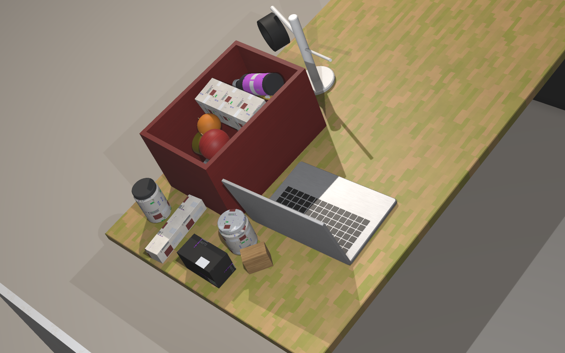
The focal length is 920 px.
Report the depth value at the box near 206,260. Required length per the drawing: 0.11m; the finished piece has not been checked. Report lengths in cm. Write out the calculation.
Physical span ~ 13.9 cm
Opposite edges: (183, 245), (230, 275)
Apparent span = sqrt((230 - 183)**2 + (275 - 245)**2) = 56 px
Depth = focal length * physical span / apparent span = 920 * 13.9 / 56 = 228.4 cm
